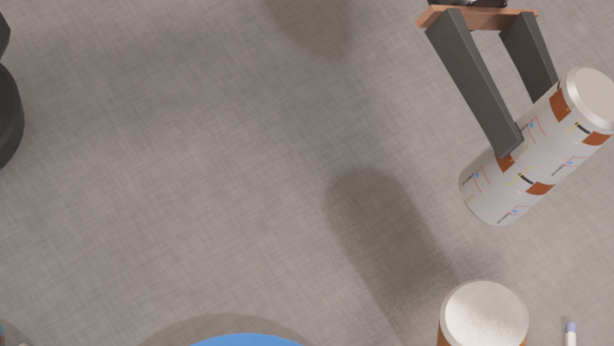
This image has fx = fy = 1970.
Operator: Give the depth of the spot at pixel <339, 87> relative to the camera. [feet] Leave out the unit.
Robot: 5.6
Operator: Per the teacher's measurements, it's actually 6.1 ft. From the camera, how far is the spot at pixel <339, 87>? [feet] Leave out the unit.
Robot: 6.1
